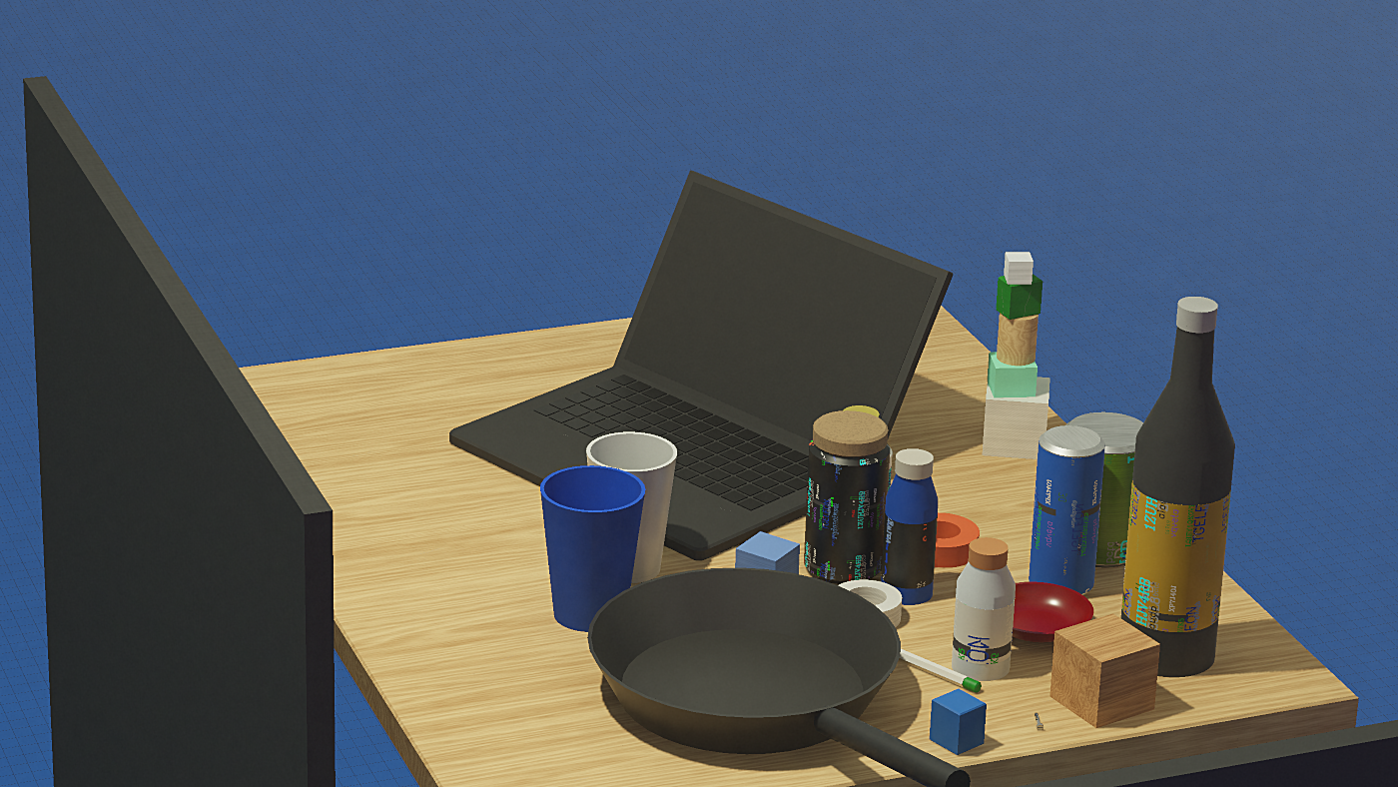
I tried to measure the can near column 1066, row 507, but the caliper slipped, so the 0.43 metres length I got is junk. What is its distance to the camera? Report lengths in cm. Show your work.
True size ≈ 13.0 cm
Endpoints: (1060, 584), (1073, 425)
Size in the image = √((1073 - 1060)² + (584 - 425)²) = 160 px
Focal length ≈ 4030 px
Distance = focal length · true size / size in the image = 4030 · 13.0 / 160 = 327.4 cm
